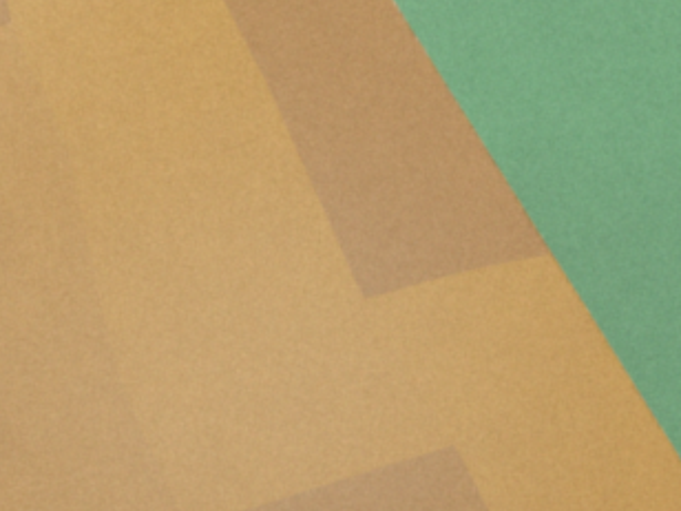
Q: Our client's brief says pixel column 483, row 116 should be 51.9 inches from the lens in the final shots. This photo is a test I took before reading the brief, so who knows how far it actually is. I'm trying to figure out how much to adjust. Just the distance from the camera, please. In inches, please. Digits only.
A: 60.9
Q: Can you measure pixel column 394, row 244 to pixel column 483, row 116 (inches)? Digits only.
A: 55.4
